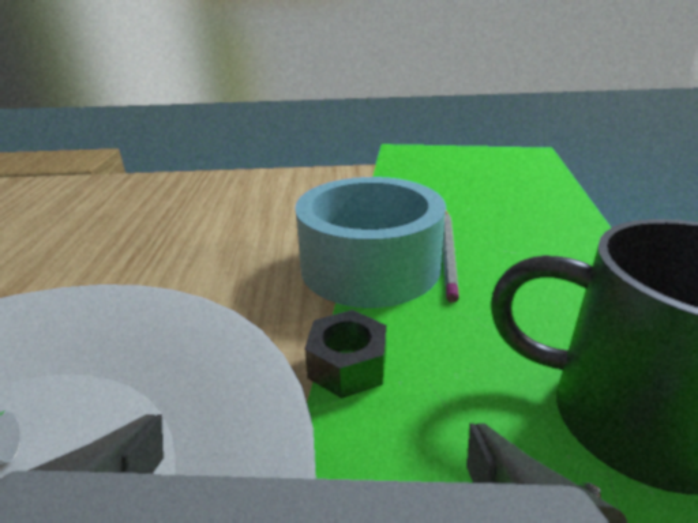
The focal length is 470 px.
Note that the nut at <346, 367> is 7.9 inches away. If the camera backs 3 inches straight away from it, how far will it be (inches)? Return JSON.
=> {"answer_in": 10.9}
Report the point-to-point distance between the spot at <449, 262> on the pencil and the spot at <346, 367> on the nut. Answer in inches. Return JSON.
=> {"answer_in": 4.9}
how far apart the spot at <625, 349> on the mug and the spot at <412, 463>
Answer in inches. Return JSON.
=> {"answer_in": 3.4}
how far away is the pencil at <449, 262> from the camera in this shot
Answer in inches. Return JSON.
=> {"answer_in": 11.6}
